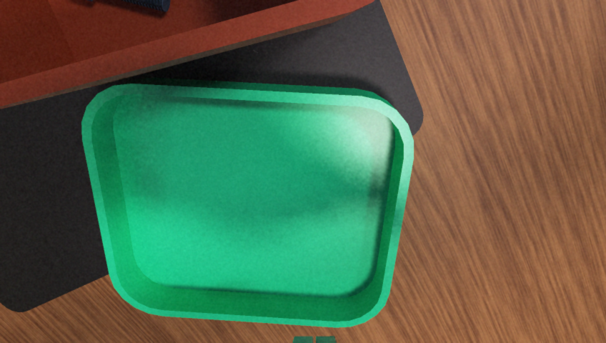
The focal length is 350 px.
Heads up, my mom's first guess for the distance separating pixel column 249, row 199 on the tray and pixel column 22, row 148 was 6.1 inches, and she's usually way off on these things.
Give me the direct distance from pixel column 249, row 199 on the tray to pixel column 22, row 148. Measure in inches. roughly 4.7 inches
